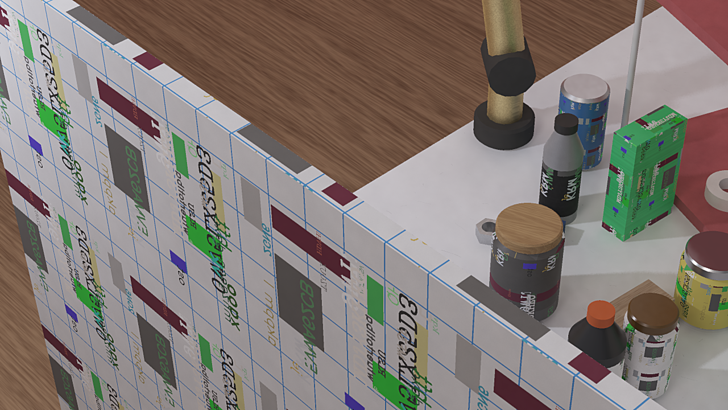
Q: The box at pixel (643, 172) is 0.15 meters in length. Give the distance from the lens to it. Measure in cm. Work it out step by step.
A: True size = 15.0 cm, as given
Endpoints: (631, 236), (653, 111)
Size in the image = √((653 - 631)² + (236 - 111)²) = 127 px
Focal length ≈ 1390 px
Distance from the camera = focal length × true size / size in the image = 1390 × 15.0 / 127 = 164.2 cm
